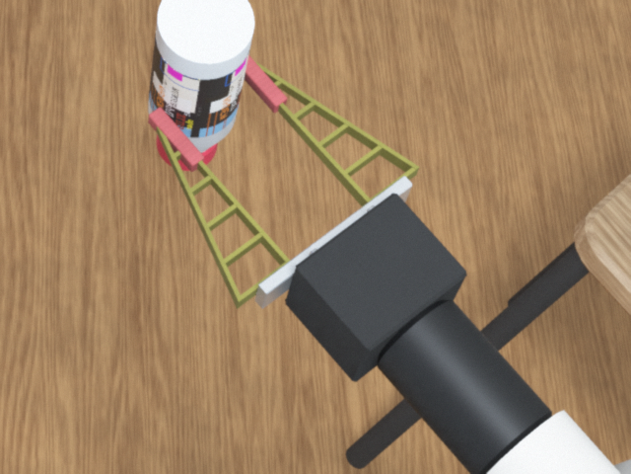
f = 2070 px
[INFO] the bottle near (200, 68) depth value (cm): 89.5
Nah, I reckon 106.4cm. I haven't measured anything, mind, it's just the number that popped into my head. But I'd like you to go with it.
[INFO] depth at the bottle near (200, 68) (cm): 89.5
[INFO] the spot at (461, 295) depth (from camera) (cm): 254.4
